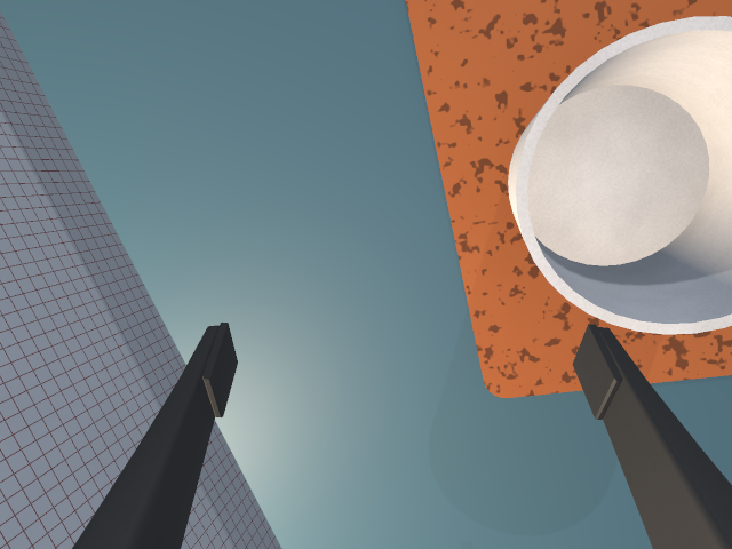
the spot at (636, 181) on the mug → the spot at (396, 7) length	4.9 inches
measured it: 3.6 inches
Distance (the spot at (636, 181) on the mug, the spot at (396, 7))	3.6 inches
